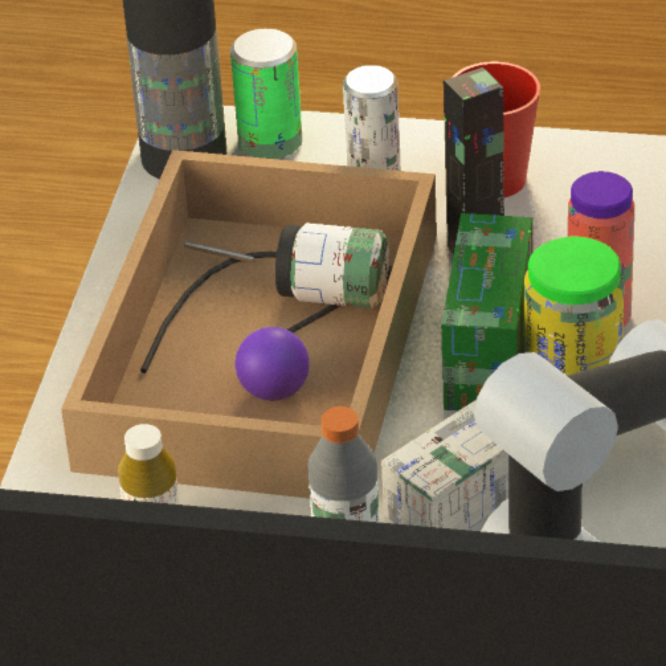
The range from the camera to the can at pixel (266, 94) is 9 ft.
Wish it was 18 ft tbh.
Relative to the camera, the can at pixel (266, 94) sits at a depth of 9 ft.
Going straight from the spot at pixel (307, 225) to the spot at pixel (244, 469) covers 1 ft.
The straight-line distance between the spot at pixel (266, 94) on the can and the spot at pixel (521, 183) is 1 ft.
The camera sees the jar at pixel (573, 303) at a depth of 7 ft.
